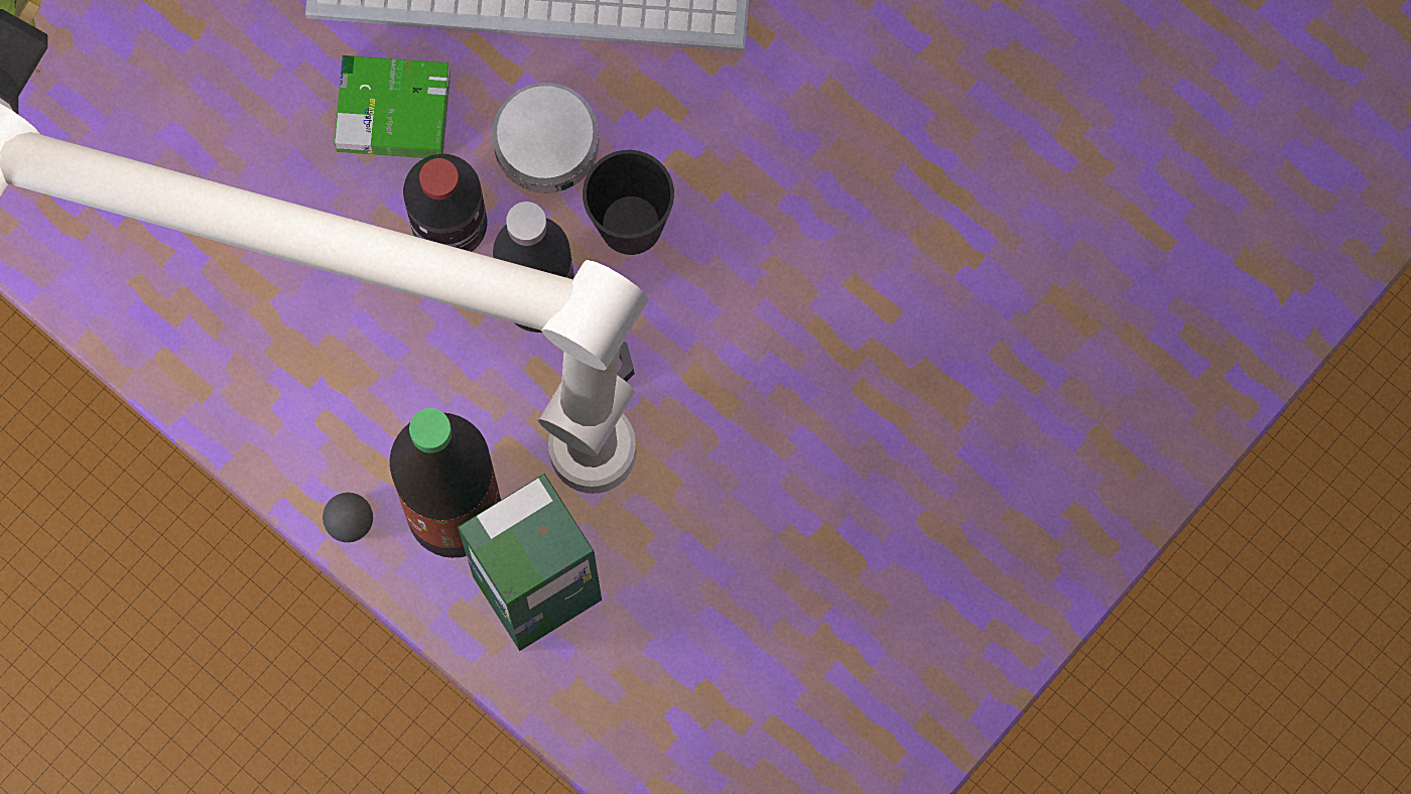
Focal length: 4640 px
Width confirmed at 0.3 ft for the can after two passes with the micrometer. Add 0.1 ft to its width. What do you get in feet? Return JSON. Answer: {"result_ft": 0.4}
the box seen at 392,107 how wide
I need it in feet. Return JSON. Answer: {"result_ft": 0.3}
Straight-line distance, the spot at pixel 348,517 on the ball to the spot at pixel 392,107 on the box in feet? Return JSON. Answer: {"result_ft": 1.2}
